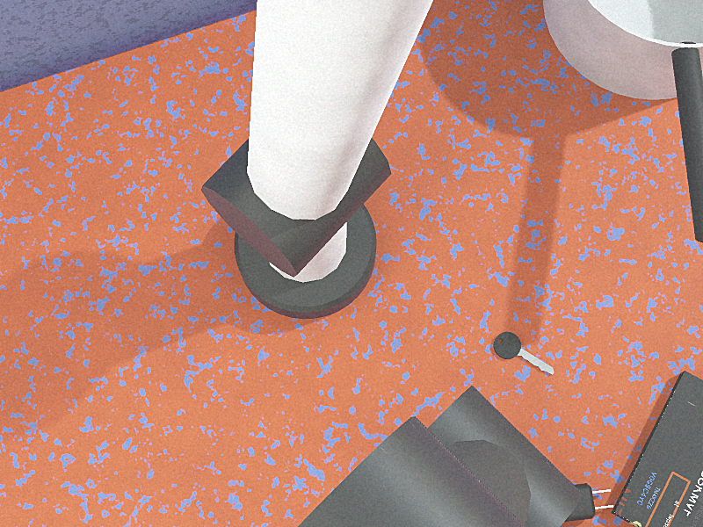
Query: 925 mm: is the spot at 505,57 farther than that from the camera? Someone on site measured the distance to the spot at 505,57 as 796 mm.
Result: No
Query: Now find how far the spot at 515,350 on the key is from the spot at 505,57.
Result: Roughly 209 mm
